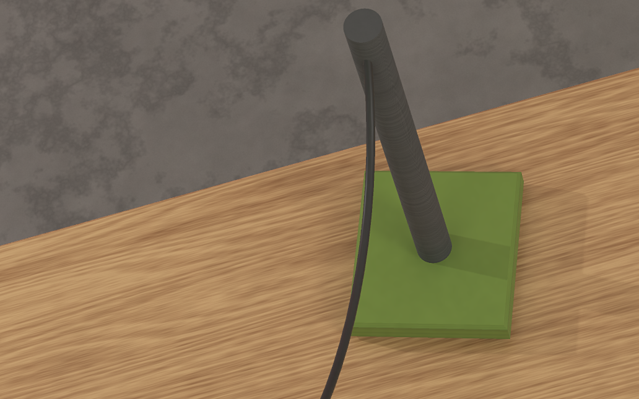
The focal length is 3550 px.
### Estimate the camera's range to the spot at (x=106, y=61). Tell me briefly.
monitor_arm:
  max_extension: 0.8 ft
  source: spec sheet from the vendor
Somewhere near 9.6 ft.

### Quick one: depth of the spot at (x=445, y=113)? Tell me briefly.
Estimated at 9.3 ft.

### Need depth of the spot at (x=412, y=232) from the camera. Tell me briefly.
6.1 ft, roughly.

